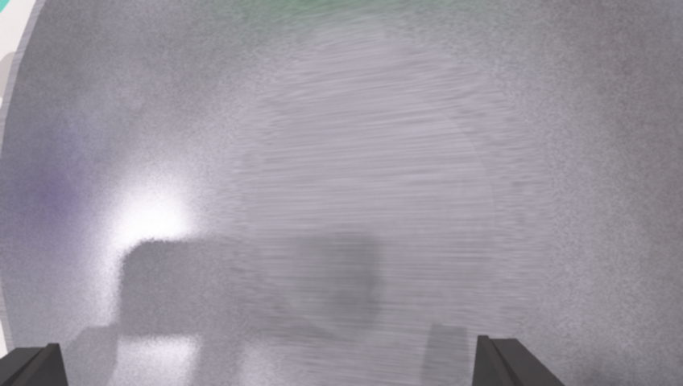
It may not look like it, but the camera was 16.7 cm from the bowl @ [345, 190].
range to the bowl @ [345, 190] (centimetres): 16.7
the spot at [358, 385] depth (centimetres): 16.4
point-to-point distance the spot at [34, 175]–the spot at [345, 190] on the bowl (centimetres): 10.7
